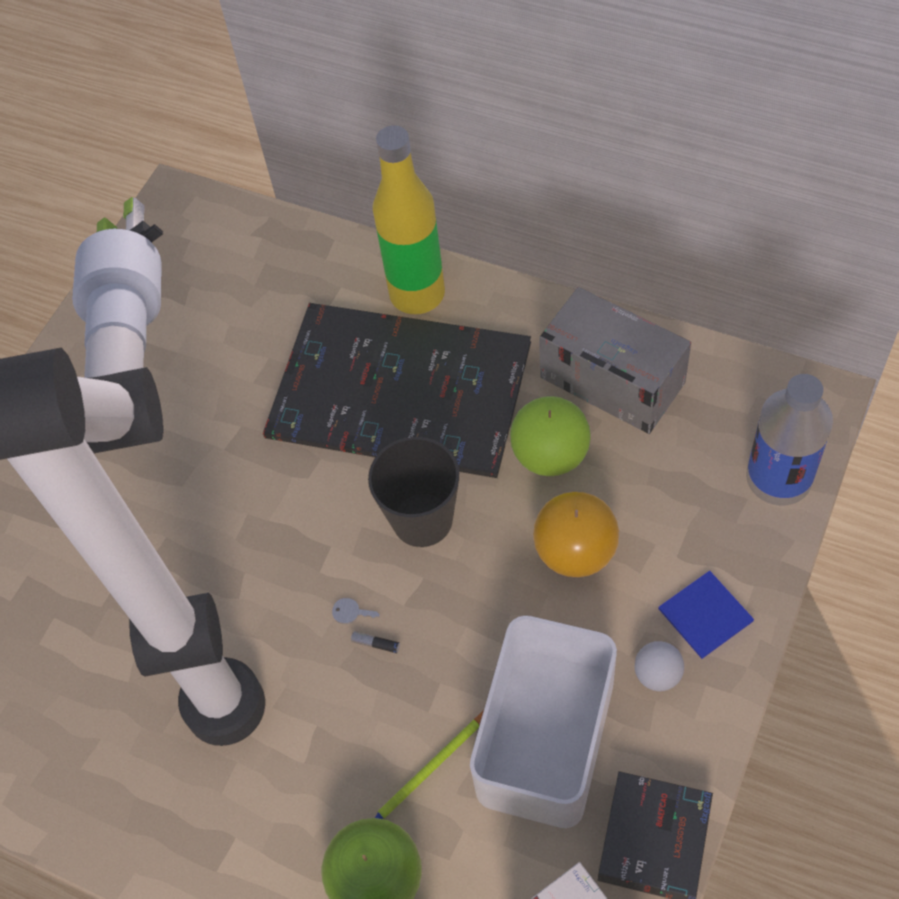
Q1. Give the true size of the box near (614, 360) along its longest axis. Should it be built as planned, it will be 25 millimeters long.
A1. 142 millimeters

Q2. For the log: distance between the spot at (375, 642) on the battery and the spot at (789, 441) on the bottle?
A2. 408 millimeters

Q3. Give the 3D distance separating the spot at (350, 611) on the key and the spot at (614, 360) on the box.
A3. 343 millimeters

